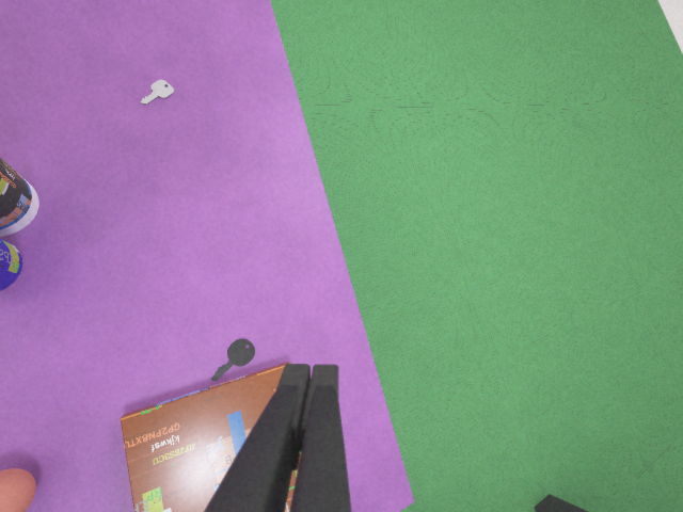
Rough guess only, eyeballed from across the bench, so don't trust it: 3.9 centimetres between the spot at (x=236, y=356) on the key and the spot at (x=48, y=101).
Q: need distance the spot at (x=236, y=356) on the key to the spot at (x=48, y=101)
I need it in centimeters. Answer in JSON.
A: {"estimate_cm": 33.1}
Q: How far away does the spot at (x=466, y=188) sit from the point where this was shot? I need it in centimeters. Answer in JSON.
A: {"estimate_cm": 153.3}
